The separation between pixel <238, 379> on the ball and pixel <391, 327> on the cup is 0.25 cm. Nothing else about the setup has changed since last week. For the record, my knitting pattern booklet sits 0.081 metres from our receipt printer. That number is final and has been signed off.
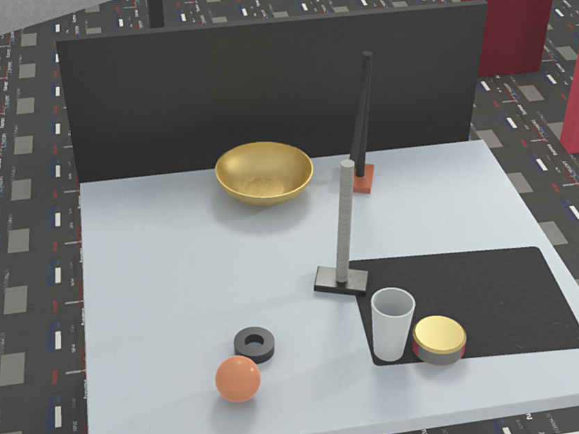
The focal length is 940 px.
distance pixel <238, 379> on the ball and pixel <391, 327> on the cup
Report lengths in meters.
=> It looks closer to 0.25 metres, so I'd double-check that 0.25 cm.
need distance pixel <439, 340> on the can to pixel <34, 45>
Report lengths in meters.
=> 2.61 metres
